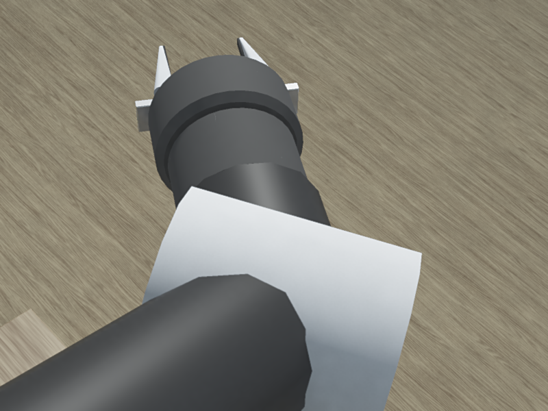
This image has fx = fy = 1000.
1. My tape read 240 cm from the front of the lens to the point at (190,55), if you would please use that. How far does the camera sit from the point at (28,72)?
Roughly 228.8 cm.
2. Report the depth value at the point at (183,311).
Roughly 39 cm.
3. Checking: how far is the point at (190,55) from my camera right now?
240 cm.
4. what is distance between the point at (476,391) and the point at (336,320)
Roughly 153.4 cm.
